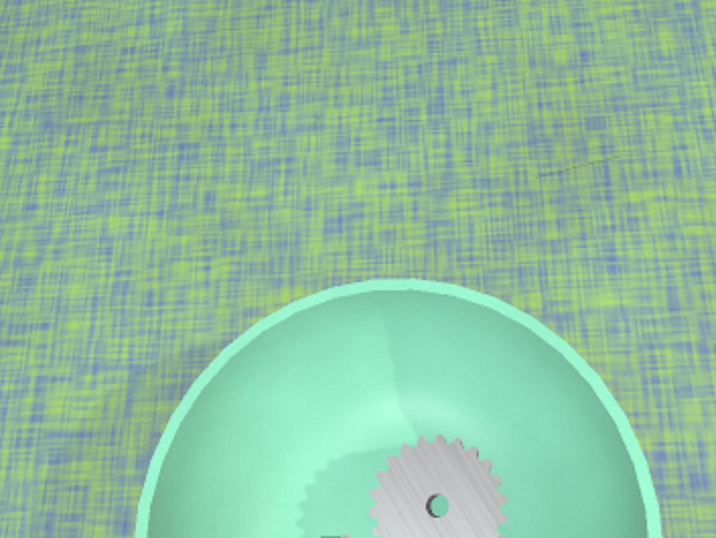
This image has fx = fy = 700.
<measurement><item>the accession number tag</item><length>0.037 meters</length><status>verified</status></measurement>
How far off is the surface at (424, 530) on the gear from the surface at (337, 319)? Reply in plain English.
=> From the surface at (424, 530) on the gear to the surface at (337, 319) it is 0.059 meters.
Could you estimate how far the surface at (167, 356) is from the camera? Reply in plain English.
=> The camera sees the surface at (167, 356) at a depth of 0.23 meters.
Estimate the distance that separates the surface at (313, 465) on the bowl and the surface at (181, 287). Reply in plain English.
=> Going straight from the surface at (313, 465) on the bowl to the surface at (181, 287) covers 0.075 meters.
